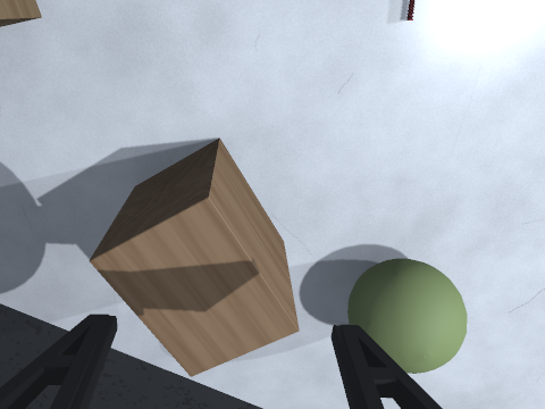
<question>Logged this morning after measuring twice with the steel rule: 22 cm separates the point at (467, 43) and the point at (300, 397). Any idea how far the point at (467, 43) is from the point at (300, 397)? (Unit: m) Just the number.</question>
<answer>0.22</answer>
